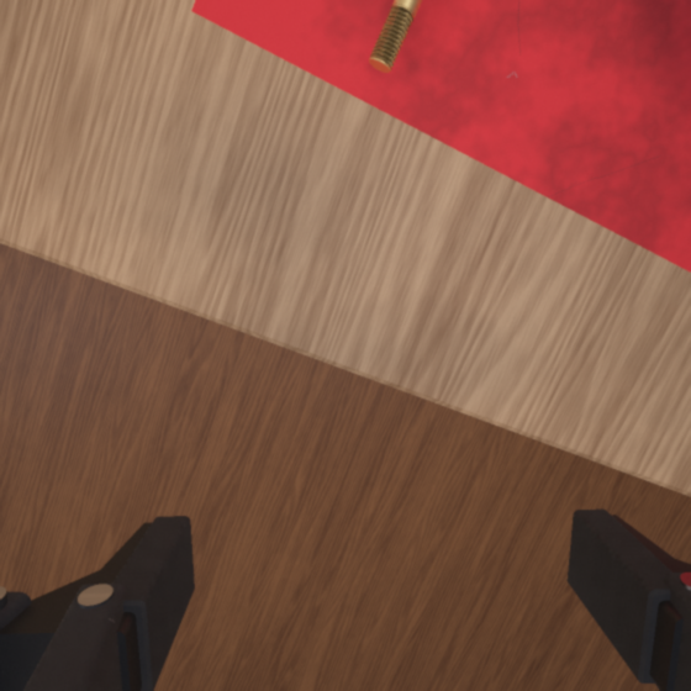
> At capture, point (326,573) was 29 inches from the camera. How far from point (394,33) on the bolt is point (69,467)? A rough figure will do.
about 29 inches
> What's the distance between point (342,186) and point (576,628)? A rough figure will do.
about 34 inches
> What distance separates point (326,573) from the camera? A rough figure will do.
29 inches
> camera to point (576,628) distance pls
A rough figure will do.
about 30 inches
